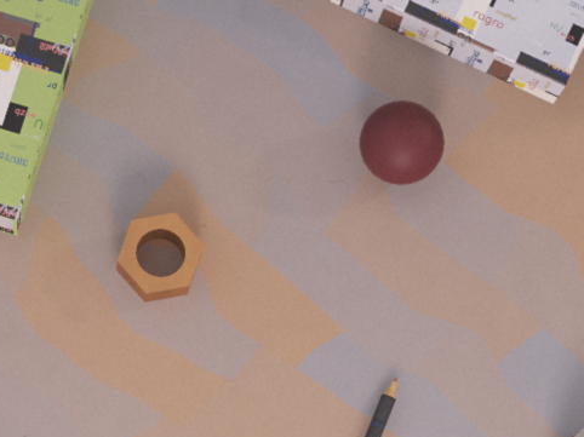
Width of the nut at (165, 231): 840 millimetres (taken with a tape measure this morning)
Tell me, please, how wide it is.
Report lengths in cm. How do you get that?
840 millimetres can't be right, so I'll go by the picture.
Depth ≈ 116.5 cm
Opposite edges: (122, 244), (196, 270)
Span in pixels = √((196 - 122)² + (270 - 244)²) = 78 px
Focal length ≈ 2330 px
Real span = depth × span in pixels / focal length = 116.5 × 78 / 2330 = 3.9 cm
